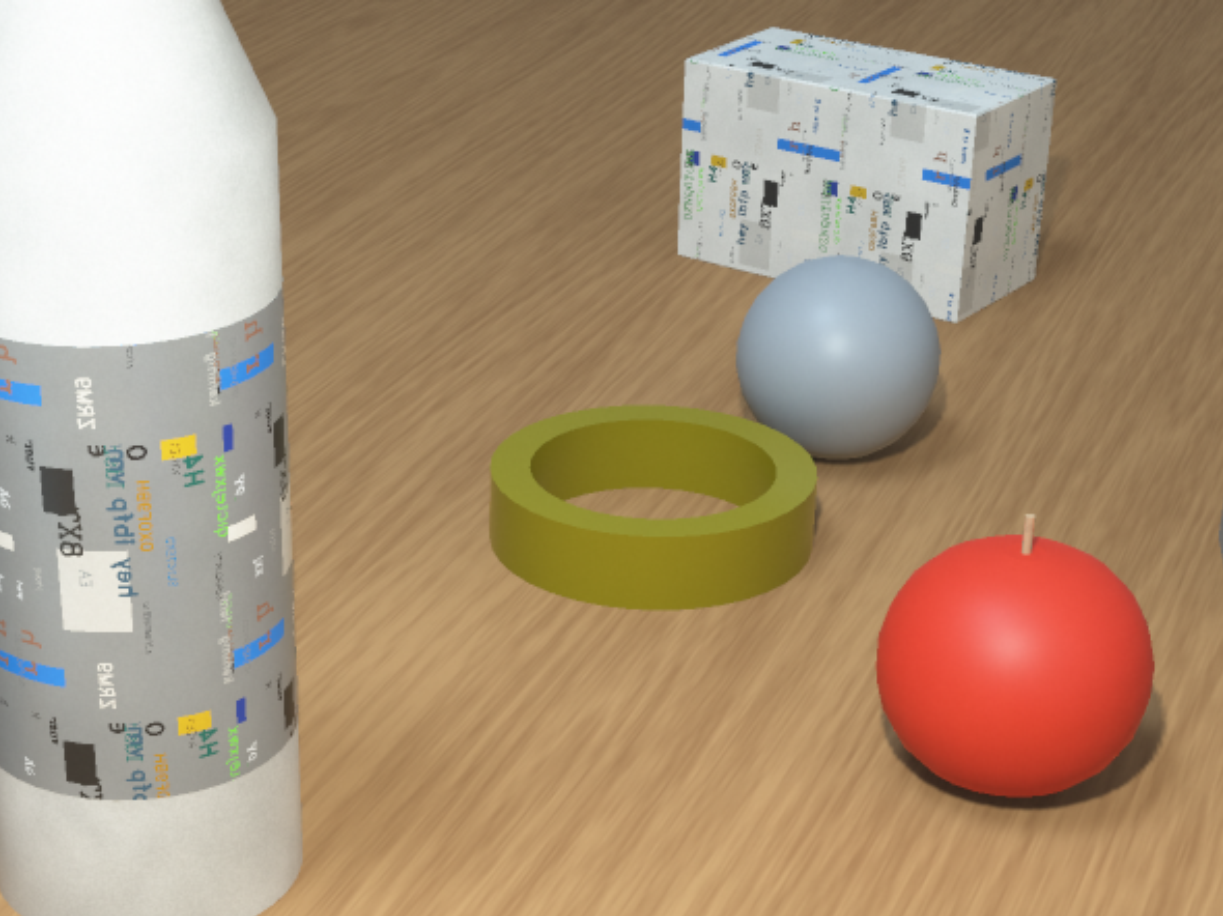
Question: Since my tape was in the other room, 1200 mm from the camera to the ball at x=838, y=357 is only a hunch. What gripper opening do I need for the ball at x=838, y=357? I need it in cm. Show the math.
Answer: Depth ~ 82.5 cm
Edges: (755, 302), (924, 408)
Span in pixels = sqrt((924 - 755)**2 + (408 - 302)**2) = 199 px
Focal length ~ 2550 px
Actual span = depth * span in pixels / focal length = 82.5 * 199 / 2550 = 6.4 cm
